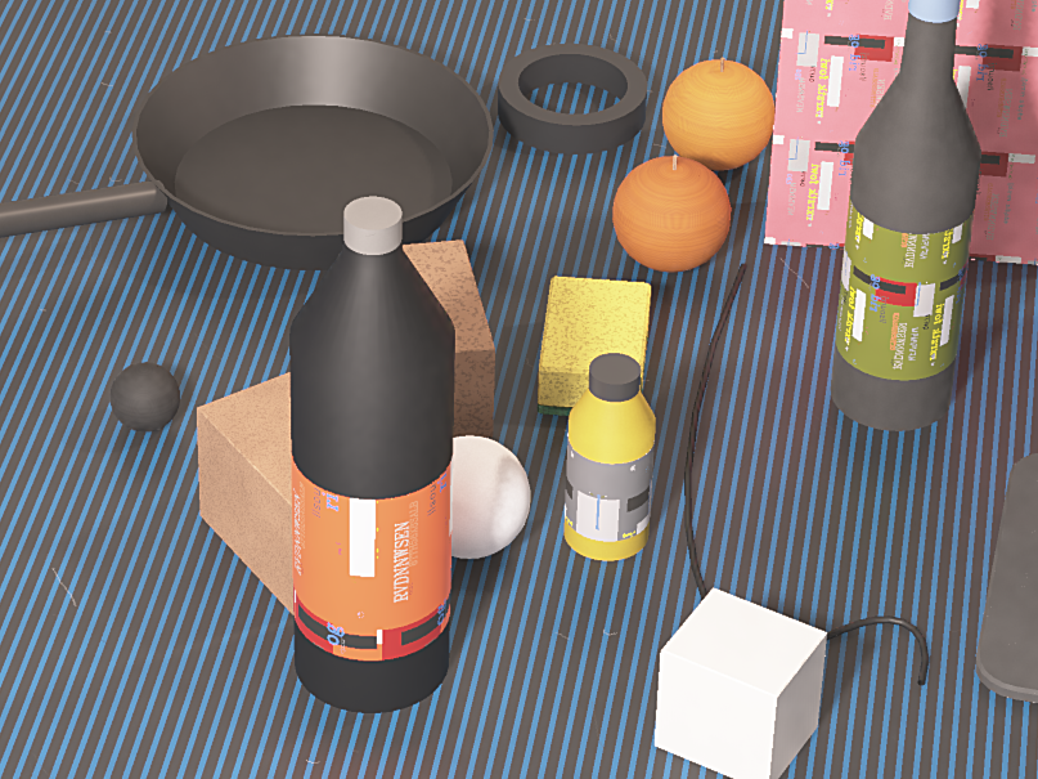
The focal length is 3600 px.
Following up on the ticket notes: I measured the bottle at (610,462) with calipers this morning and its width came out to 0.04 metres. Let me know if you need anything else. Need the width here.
0.04 metres
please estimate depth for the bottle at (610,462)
about 1.69 metres
